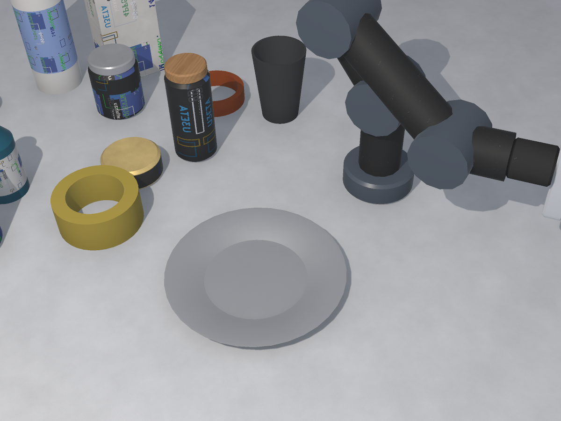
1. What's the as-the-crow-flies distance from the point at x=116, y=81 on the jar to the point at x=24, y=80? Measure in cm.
23.3
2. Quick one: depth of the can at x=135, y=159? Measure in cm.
101.8
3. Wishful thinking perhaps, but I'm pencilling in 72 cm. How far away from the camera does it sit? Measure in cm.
101.8
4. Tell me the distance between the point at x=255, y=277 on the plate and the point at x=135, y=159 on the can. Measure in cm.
25.9
